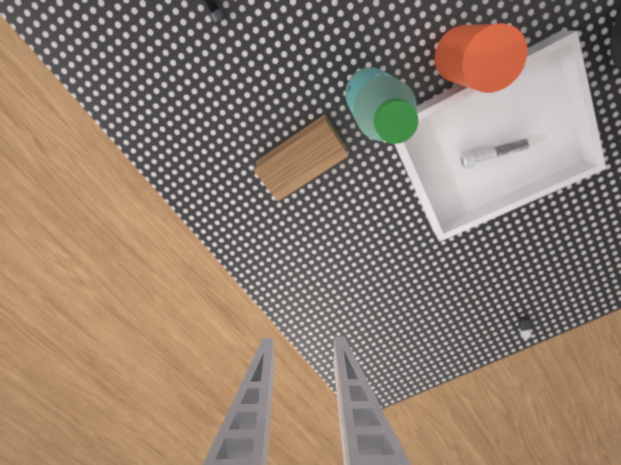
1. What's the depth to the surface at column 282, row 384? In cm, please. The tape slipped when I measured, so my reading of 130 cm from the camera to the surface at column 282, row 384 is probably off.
151.7
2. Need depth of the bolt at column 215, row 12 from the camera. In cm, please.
37.1
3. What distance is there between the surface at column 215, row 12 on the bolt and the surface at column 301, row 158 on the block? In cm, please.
15.7
